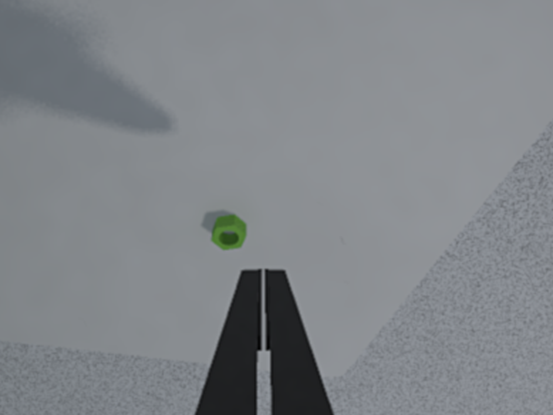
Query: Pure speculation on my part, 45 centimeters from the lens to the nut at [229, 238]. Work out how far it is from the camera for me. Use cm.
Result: 21.4
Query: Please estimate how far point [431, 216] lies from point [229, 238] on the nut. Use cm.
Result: 12.8
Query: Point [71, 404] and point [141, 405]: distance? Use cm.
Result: 6.8
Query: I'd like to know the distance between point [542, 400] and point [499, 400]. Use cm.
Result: 4.9
